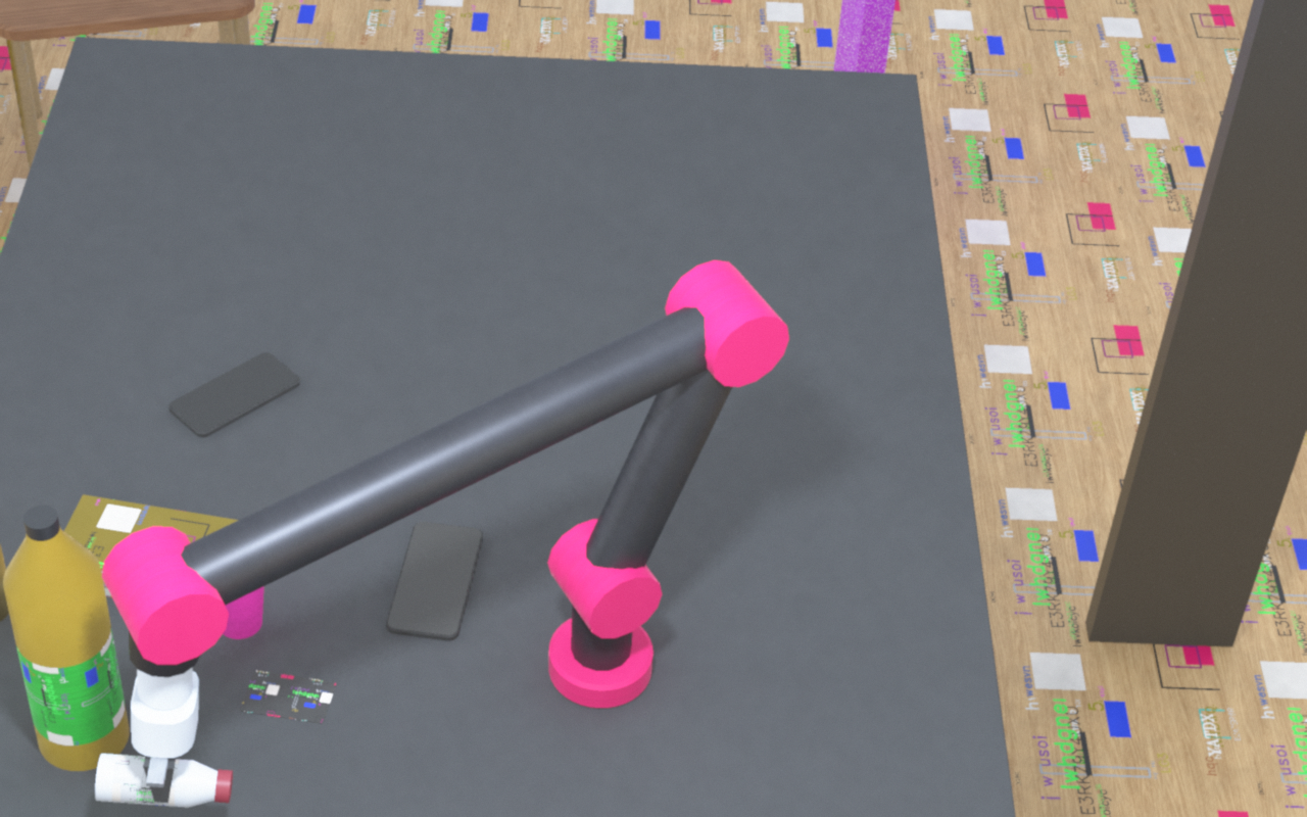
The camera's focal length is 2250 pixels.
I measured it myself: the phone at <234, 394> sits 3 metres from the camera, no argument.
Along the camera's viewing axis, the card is 2.64 metres out.
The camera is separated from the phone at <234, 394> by 3 metres.
